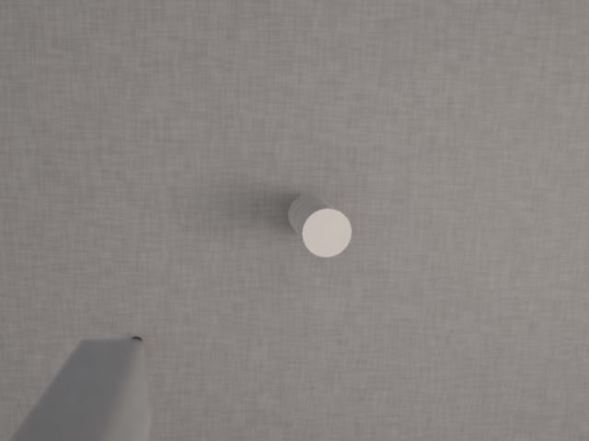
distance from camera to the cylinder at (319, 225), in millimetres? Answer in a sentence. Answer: It's roughly 296mm from the lens.
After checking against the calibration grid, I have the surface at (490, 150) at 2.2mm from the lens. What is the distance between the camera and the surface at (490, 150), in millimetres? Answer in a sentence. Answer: I think there's been a mix-up: it looks like 371mm, not 2.2mm.
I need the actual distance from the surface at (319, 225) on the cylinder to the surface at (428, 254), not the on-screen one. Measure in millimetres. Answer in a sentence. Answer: The distance is about 121mm.
